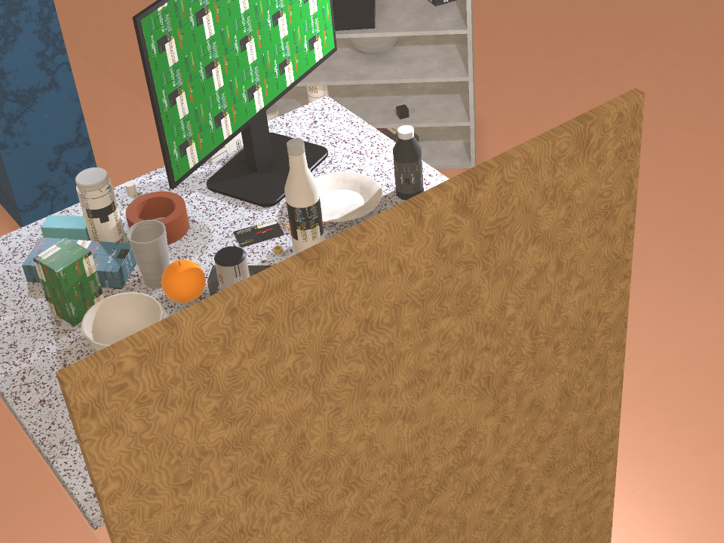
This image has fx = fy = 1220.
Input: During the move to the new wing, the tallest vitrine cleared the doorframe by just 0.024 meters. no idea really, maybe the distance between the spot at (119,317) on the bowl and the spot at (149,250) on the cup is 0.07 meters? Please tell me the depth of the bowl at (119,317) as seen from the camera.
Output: 2.1 meters.
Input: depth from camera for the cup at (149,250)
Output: 2.12 meters.
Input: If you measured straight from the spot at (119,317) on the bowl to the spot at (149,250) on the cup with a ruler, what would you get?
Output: 0.13 meters.
